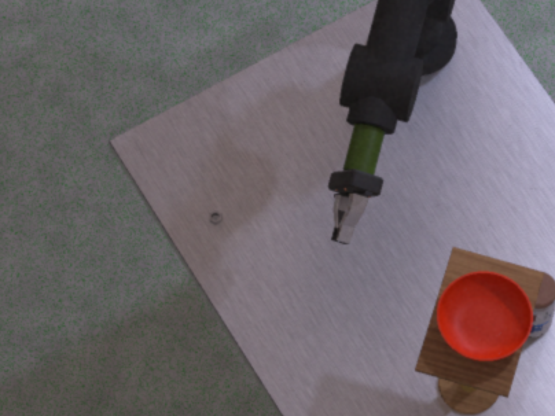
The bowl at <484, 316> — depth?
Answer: Maybe 3.5 m.
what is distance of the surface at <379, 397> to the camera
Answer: It's 3.74 m away.
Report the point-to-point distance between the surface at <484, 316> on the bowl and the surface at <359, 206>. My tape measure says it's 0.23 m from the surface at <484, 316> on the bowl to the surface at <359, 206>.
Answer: I get 0.23 m.
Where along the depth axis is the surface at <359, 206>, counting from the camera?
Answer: The depth is 3.28 m.
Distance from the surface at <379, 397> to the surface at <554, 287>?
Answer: It comes to 0.3 m.
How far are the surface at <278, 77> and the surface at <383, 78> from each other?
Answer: It comes to 0.41 m.
